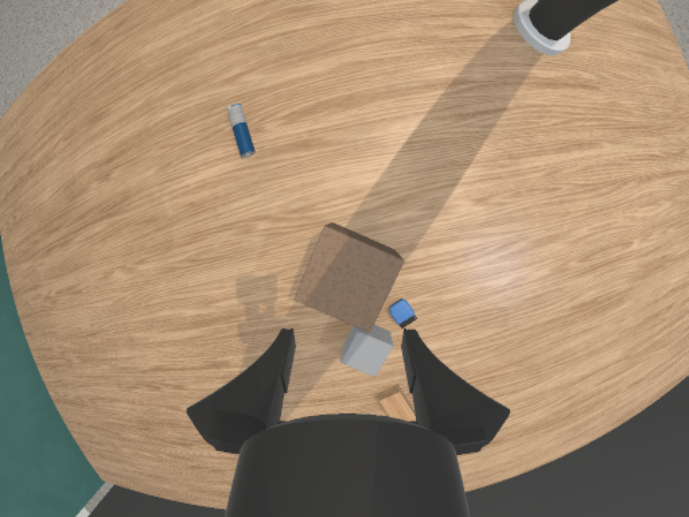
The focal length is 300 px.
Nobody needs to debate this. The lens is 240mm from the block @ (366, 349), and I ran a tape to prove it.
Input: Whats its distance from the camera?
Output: 240mm
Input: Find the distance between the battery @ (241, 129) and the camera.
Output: ~236mm
